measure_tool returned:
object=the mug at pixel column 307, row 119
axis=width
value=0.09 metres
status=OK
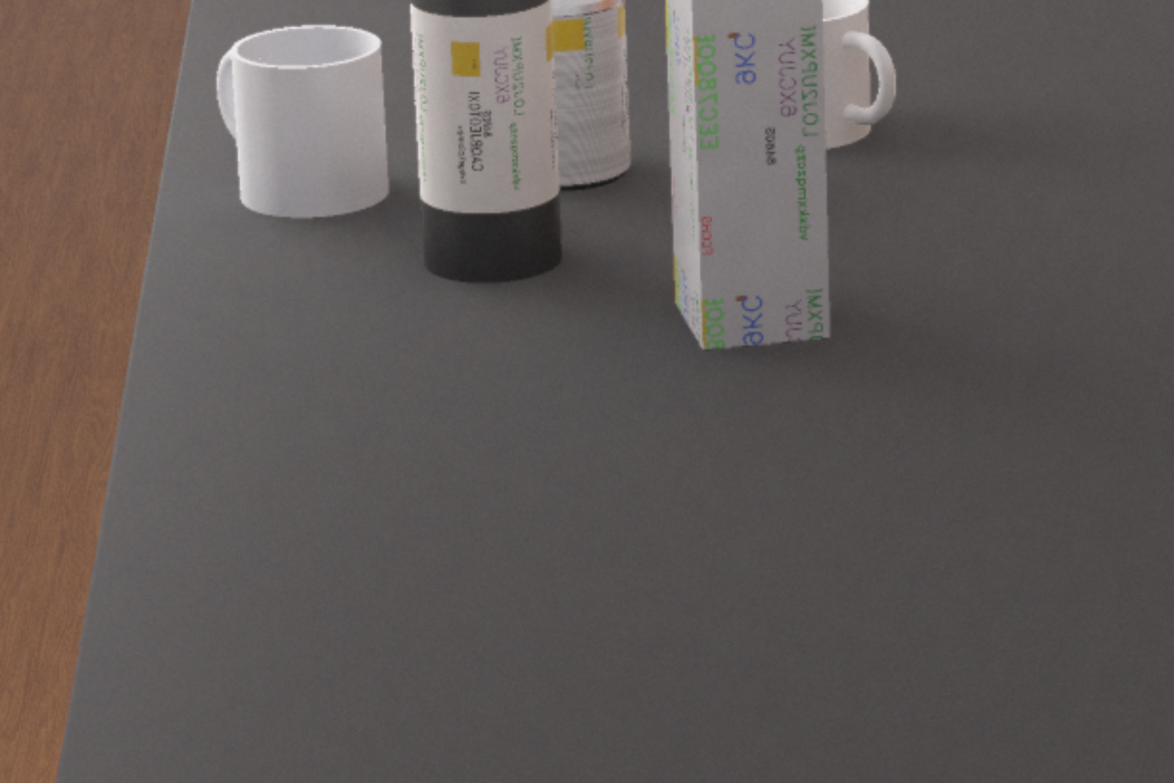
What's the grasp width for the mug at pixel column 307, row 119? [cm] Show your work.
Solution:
True span = 9.0 cm (your figure)
There's nothing to calculate: the width is 9.0 cm.
